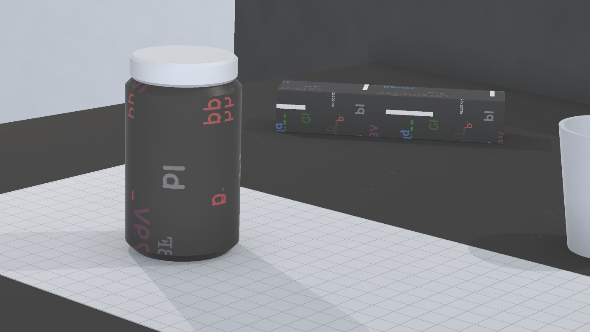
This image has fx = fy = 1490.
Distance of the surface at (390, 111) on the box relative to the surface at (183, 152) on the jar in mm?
398
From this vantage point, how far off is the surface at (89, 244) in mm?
984
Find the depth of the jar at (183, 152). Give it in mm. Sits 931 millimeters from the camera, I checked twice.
931
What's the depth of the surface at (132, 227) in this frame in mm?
959
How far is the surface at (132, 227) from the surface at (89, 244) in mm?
42
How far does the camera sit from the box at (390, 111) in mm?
1296
